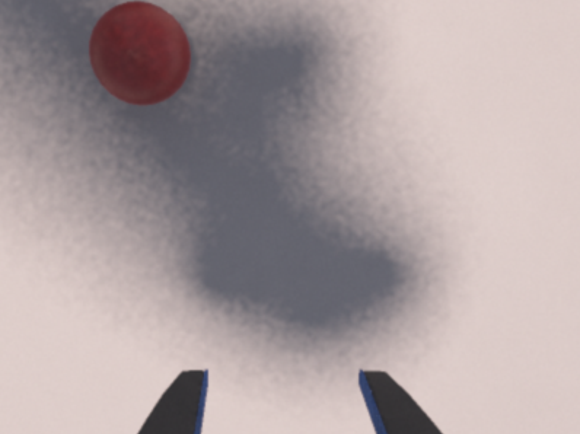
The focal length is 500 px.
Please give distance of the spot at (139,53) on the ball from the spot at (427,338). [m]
0.196 metres
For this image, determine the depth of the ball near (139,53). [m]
0.18 metres
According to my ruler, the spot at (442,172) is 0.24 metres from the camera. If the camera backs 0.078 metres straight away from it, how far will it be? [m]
0.318 metres
